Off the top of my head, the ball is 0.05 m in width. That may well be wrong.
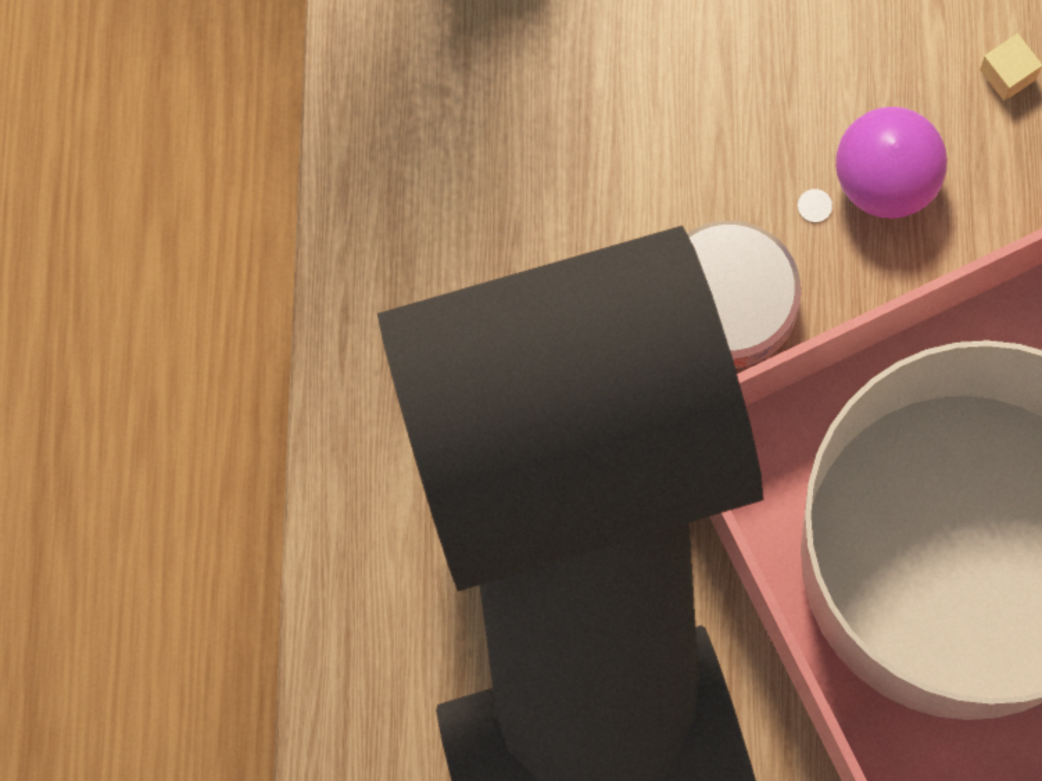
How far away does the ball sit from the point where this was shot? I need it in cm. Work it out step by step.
Physical size ≈ 6.5 cm
Opposite edges: (835, 162), (946, 162)
Size in the image = 946 − 835 = 111 px
Focal length ≈ 2570 px
Depth = focal length × physical size / size in the image = 2570 × 6.5 / 111 = 150.5 cm
